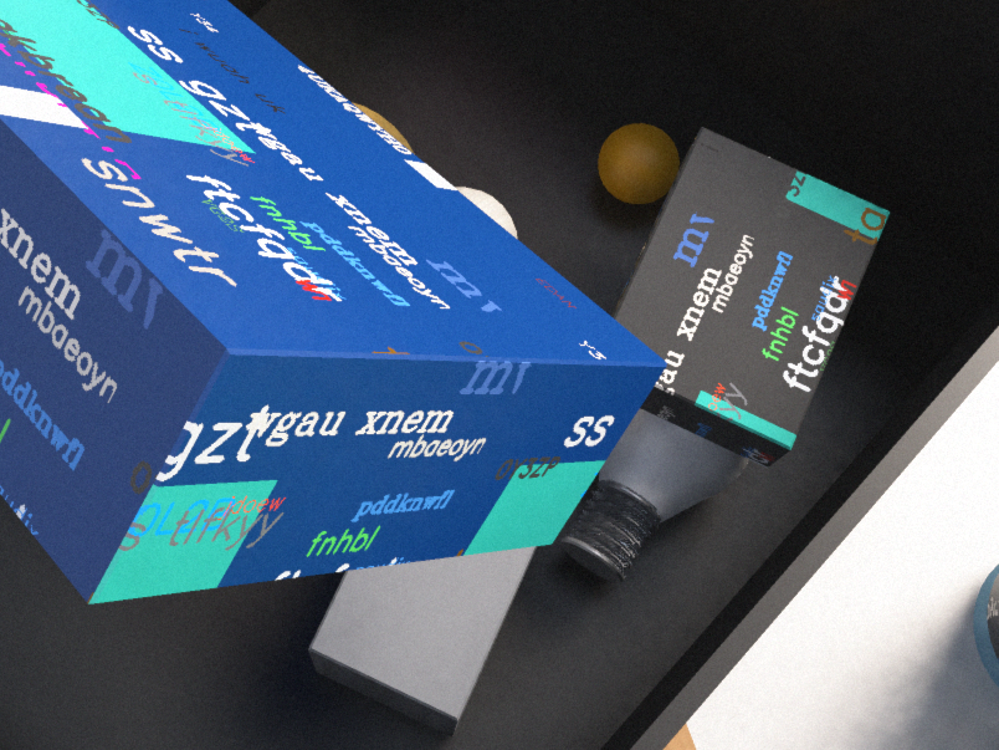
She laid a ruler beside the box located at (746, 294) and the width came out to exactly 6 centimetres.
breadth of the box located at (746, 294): 6 centimetres.
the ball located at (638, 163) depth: 54.1 centimetres.
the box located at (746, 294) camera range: 47.3 centimetres.
